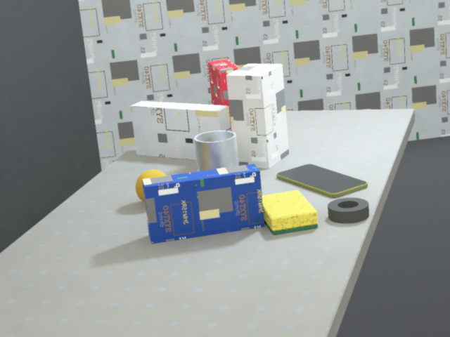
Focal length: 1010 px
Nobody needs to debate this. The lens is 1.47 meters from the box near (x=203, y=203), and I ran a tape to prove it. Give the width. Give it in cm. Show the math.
Distance = 147.0 cm (given)
Edge pixels: (199, 171), (208, 234)
Size in pixels = sqrt((208 - 199)**2 + (234 - 171)**2) = 64 px
Real size = distance * size in pixels / focal length = 147.0 * 64 / 1010 = 9.3 cm
